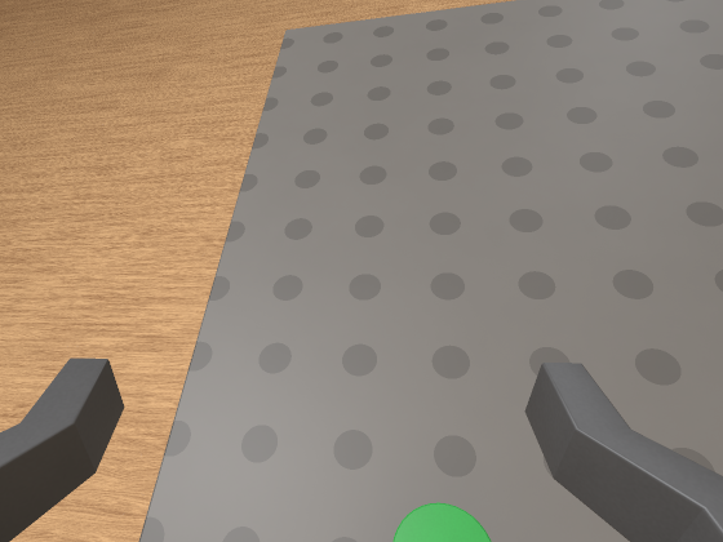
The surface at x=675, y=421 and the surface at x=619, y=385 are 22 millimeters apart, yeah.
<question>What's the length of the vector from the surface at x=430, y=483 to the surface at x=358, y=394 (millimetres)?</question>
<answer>Straight line: 47 millimetres.</answer>
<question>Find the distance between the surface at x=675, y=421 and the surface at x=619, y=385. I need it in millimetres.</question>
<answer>It's 22 millimetres.</answer>
